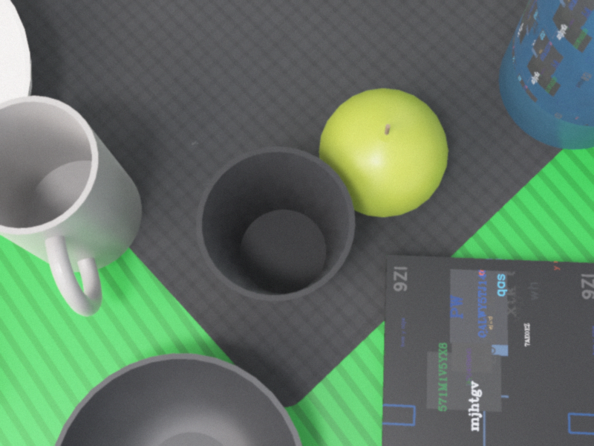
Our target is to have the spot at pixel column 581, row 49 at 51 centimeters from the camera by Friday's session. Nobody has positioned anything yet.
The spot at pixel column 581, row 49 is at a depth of 40 centimeters.
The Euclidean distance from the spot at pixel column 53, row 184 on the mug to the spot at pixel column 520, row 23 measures 29 centimeters.
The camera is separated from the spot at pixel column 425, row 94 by 52 centimeters.
